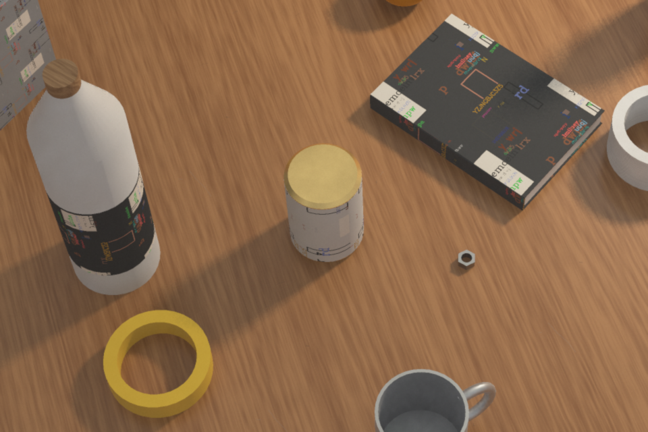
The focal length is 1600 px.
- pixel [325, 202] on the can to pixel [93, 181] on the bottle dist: 0.22m
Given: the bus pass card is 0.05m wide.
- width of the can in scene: 0.07m
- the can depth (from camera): 1.49m
